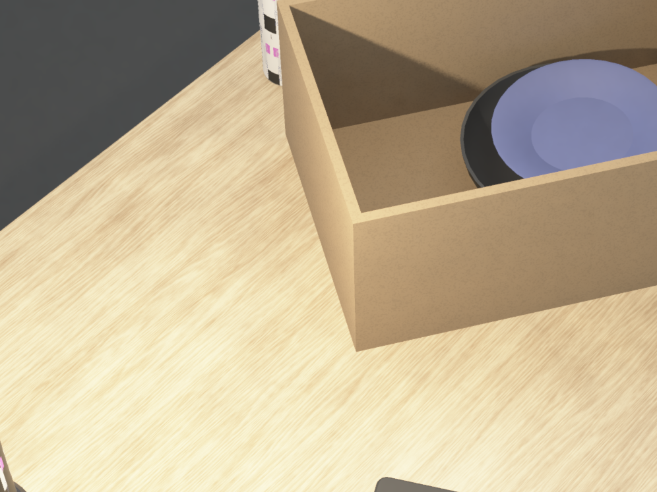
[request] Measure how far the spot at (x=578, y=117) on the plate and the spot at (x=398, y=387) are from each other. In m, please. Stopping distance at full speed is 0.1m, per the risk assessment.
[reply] 0.32m
